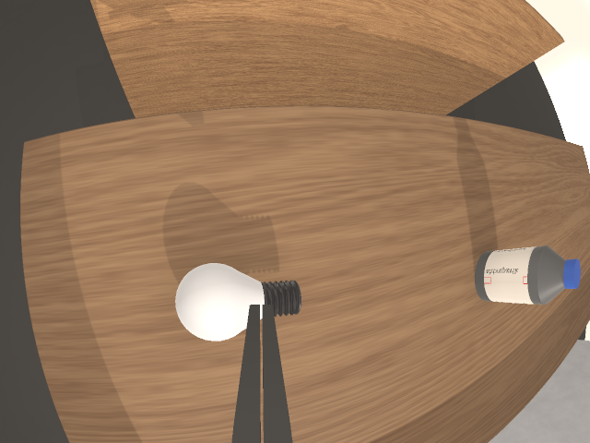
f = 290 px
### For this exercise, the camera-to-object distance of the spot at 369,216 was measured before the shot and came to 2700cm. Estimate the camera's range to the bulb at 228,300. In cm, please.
16.3cm.

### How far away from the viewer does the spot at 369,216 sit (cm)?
2700cm can't be right. It looks like about 26.1cm.

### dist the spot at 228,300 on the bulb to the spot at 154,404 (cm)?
12.7cm.

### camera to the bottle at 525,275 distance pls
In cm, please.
23.2cm.

